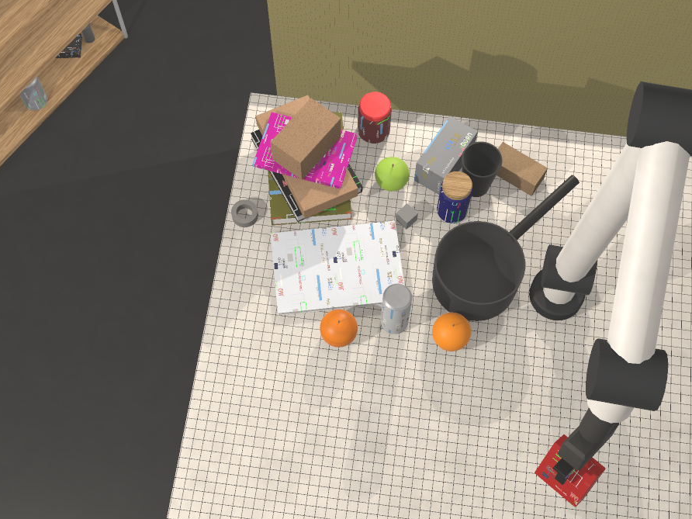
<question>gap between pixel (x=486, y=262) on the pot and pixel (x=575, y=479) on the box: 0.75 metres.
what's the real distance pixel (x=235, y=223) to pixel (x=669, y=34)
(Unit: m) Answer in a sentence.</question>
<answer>Going straight from pixel (x=235, y=223) to pixel (x=669, y=34) covers 1.21 metres.</answer>
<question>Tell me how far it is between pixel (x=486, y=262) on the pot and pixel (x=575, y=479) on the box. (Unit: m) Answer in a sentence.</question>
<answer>The straight-line distance between pixel (x=486, y=262) on the pot and pixel (x=575, y=479) on the box is 0.75 metres.</answer>
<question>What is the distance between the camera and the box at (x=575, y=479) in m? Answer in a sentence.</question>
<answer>Along the camera's viewing axis, the box at (x=575, y=479) is 1.82 metres out.</answer>
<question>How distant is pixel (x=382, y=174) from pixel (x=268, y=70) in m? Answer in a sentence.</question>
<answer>A string stretched from pixel (x=268, y=70) to pixel (x=382, y=174) would measure 1.29 metres.</answer>
